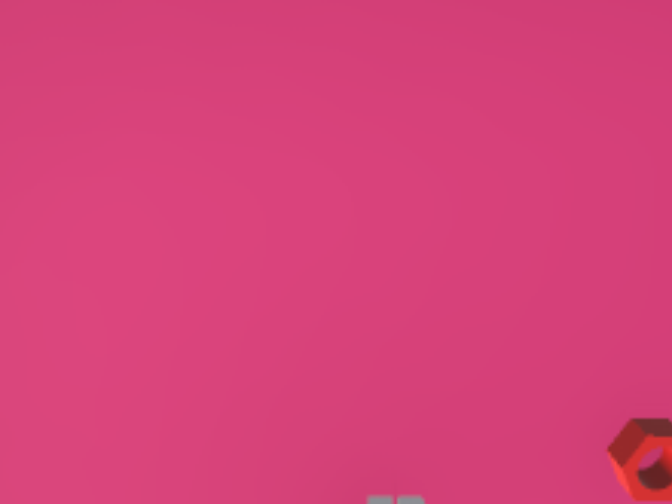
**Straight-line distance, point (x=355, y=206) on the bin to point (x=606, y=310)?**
~0.038 meters.

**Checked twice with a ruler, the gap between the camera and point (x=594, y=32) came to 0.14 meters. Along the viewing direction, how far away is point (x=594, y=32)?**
0.14 meters.

